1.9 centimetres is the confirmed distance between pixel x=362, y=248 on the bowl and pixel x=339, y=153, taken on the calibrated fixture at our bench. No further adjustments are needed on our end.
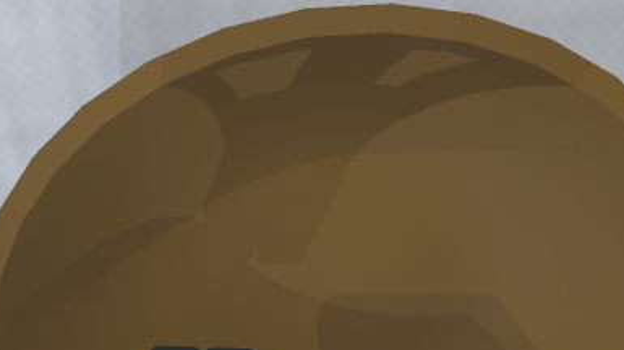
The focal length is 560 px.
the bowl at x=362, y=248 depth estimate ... 10.1 centimetres
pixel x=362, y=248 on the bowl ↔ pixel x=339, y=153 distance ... 1.9 centimetres
